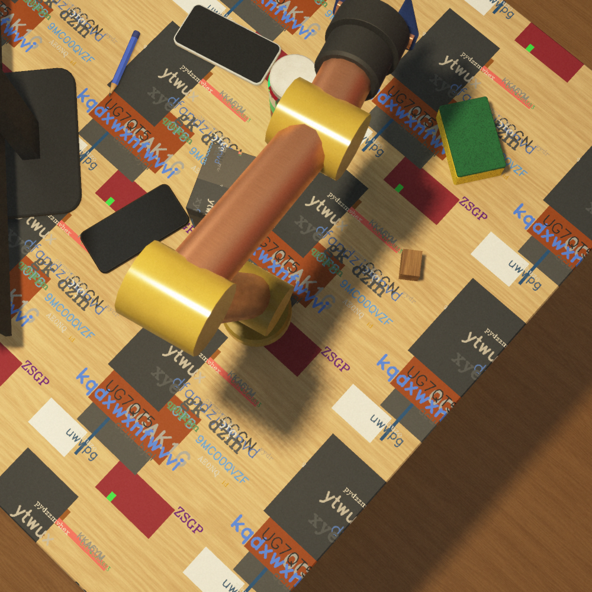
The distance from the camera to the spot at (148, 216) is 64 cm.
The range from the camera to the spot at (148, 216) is 64 cm.
